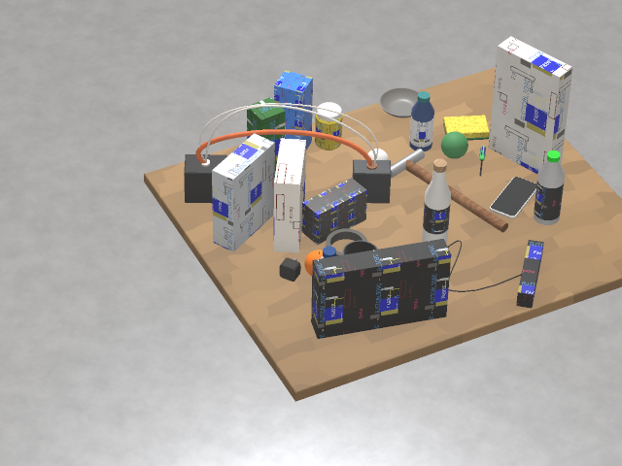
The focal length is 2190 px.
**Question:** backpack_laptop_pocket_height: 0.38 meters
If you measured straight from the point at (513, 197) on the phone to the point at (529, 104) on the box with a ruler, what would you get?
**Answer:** 0.23 meters

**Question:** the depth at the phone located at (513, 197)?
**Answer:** 5.25 meters

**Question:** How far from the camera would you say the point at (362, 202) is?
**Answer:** 5.15 meters

